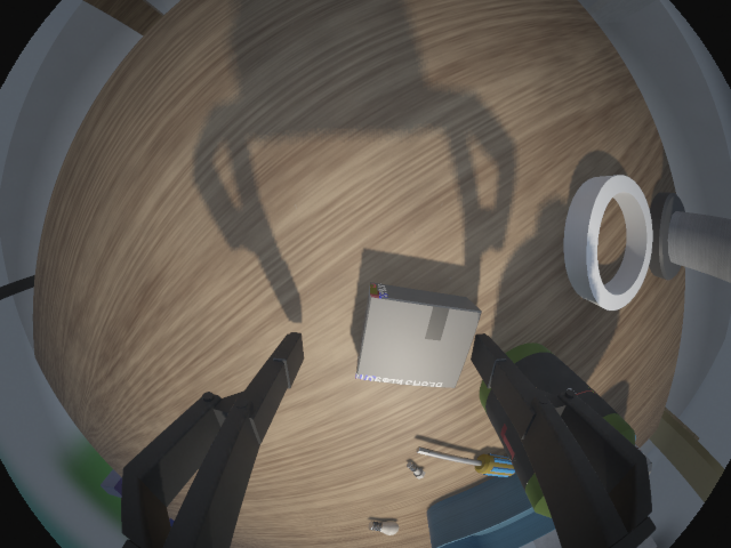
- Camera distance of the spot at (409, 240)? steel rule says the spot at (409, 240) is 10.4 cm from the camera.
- 10.4 cm
